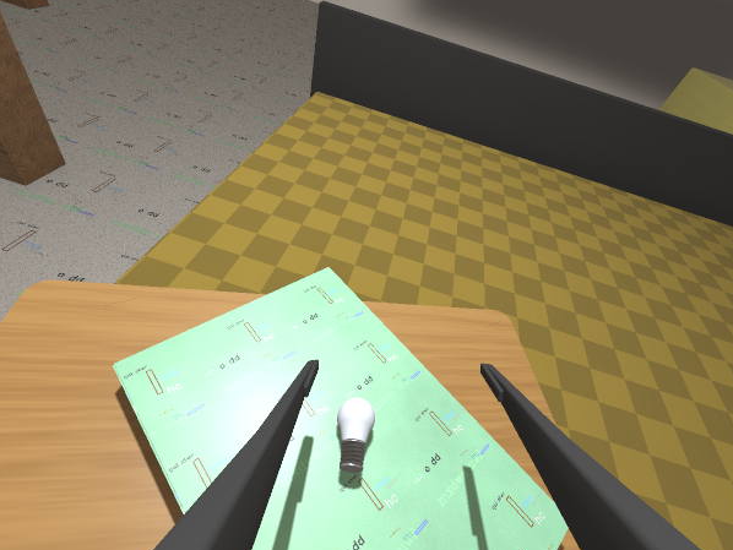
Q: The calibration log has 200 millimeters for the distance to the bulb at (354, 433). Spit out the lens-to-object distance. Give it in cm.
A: 20 centimeters
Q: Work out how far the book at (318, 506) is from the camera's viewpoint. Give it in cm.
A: about 18.9 centimeters
